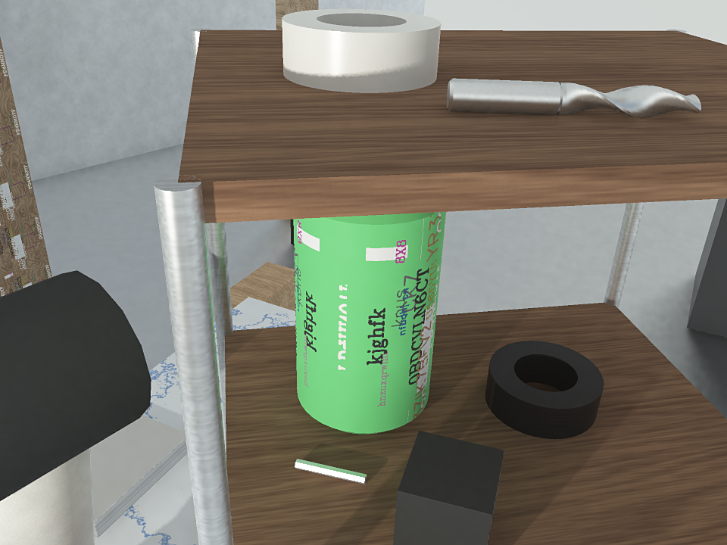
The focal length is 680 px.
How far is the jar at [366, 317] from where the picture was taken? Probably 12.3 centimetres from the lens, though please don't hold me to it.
29 centimetres
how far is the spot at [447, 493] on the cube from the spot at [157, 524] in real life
55.7 centimetres
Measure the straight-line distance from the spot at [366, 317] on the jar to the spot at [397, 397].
4.9 centimetres
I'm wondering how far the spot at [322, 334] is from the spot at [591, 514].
13.9 centimetres
